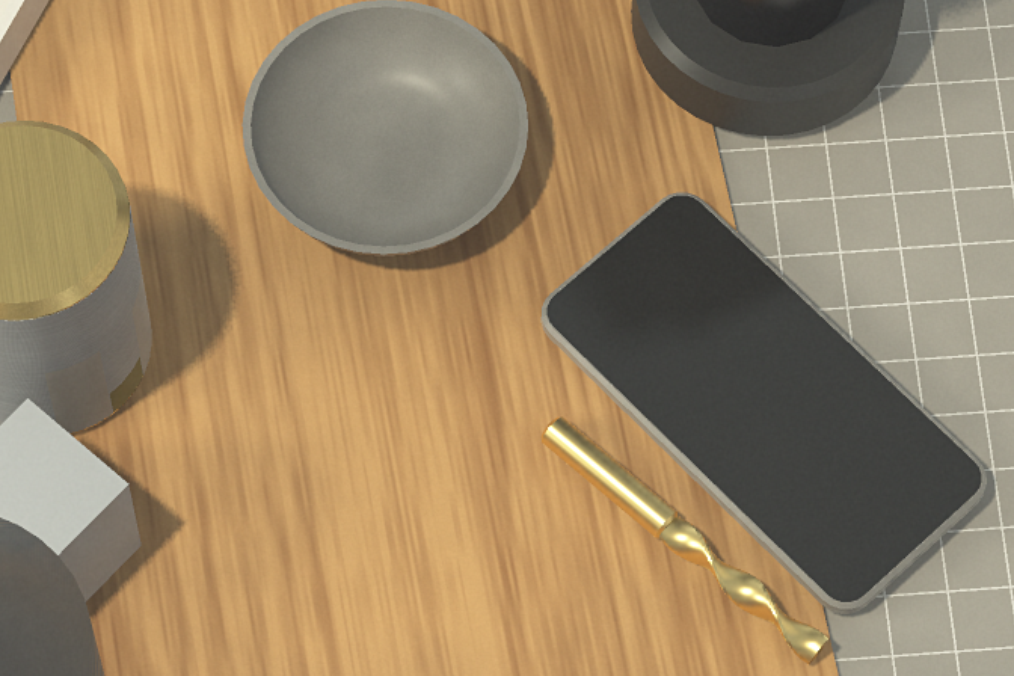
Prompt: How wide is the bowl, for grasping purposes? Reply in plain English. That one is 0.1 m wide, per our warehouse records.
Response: 0.1 m wide.

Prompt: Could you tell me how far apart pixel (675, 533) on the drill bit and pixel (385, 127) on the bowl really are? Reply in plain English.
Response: It comes to 0.19 m.

